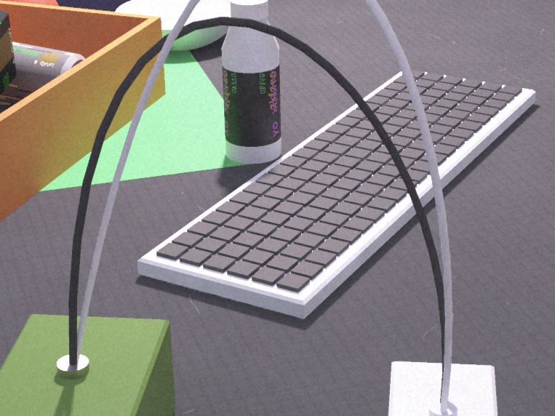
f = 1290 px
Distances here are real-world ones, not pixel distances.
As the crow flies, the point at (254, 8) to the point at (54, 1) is 38.7cm.
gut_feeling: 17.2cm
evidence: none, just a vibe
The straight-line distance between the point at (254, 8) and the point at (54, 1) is 38.7cm.
